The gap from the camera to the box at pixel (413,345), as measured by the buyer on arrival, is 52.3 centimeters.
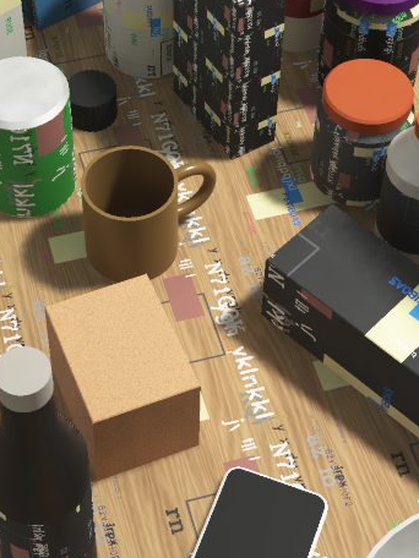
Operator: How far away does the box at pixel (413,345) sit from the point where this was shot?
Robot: 52.3 centimeters
